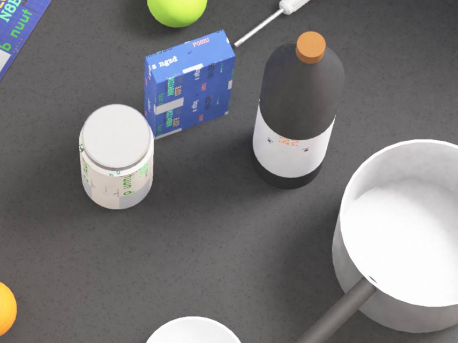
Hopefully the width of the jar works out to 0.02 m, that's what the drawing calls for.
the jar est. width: 0.08 m
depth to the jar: 1.93 m
